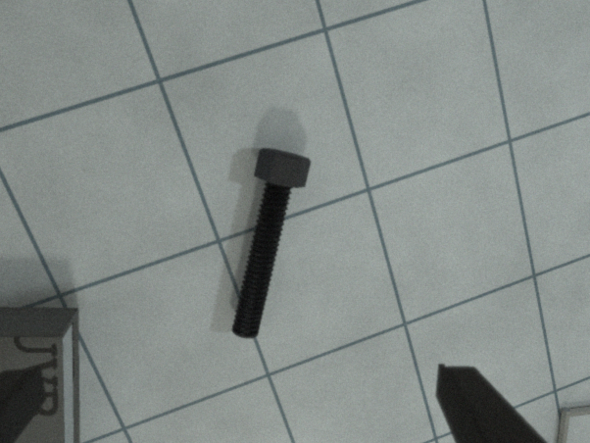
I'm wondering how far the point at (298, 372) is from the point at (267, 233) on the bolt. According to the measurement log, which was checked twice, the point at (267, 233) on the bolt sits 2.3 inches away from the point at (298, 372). 2.3 inches.
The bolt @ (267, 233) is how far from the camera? 6.2 inches.
